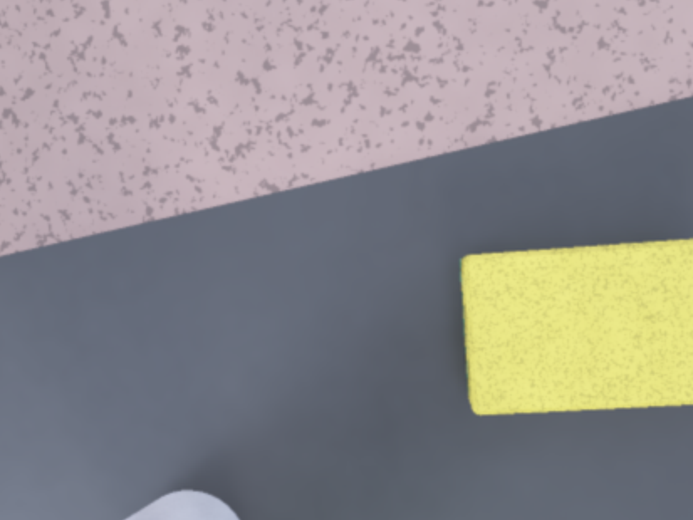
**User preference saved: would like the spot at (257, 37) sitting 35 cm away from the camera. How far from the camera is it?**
26.2 cm.

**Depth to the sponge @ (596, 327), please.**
21.8 cm.

